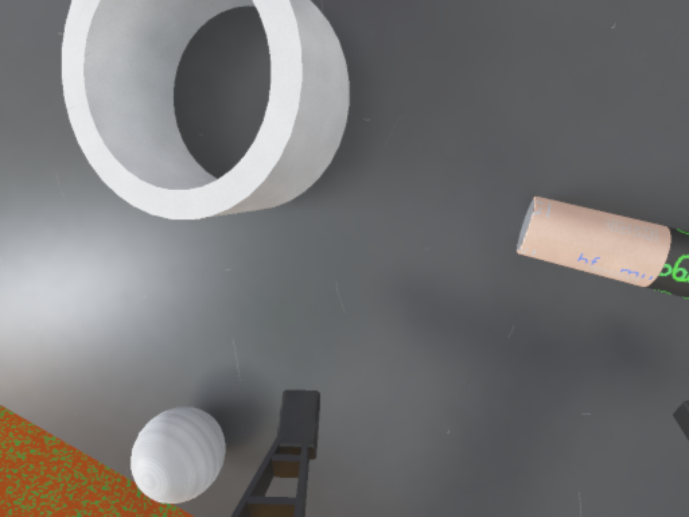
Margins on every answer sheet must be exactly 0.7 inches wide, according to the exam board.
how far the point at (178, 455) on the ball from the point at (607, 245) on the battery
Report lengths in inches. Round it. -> 8 inches.
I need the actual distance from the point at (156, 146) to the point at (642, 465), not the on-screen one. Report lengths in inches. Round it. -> 9 inches.
